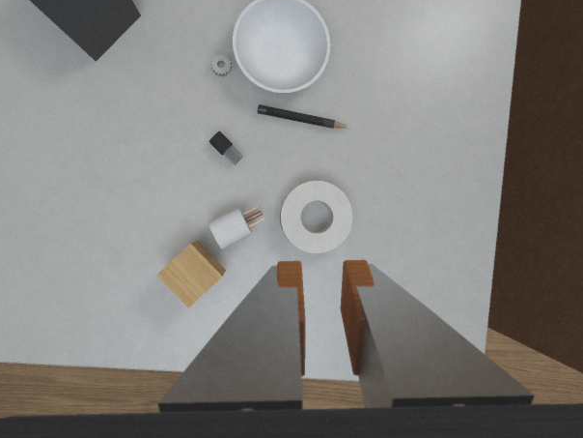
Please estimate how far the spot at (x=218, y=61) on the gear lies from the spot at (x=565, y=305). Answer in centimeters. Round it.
58
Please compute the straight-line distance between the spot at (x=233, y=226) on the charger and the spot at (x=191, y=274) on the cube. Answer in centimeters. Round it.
6
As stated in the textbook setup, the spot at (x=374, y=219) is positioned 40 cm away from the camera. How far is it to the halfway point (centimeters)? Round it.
20
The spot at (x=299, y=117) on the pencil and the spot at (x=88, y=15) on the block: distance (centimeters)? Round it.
20
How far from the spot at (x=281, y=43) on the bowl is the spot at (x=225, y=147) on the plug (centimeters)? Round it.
12
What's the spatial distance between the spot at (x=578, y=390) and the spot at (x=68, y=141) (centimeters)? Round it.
155
